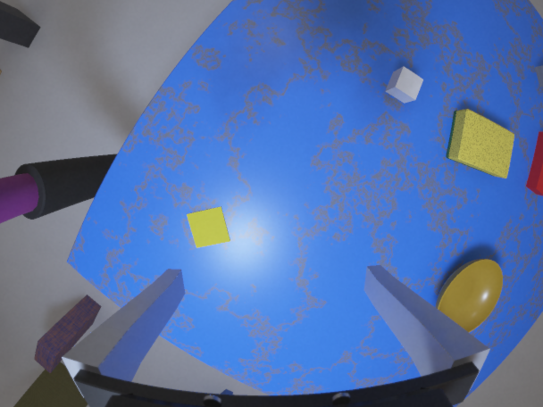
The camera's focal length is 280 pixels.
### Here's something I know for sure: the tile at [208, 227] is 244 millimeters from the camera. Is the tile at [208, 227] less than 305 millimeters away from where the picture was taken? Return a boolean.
true

